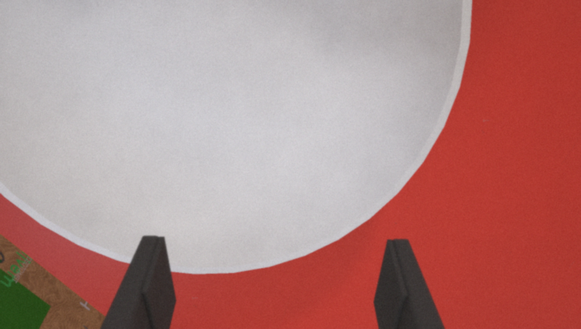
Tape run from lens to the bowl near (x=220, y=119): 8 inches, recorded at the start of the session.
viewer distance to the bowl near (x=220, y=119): 8 inches
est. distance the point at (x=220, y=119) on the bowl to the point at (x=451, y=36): 4 inches
